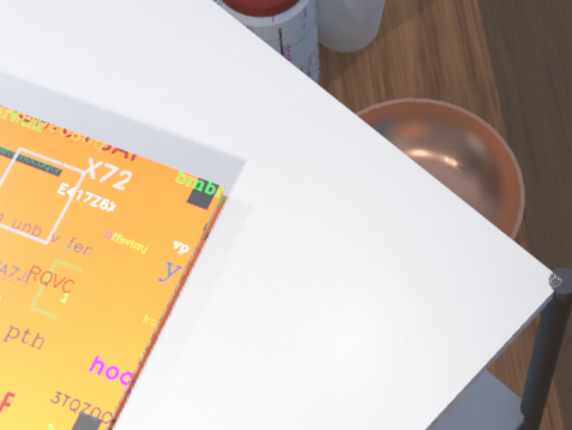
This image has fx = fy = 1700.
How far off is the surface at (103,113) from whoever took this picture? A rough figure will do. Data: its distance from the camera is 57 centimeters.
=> 57 centimeters
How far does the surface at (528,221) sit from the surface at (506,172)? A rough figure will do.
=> 79 centimeters
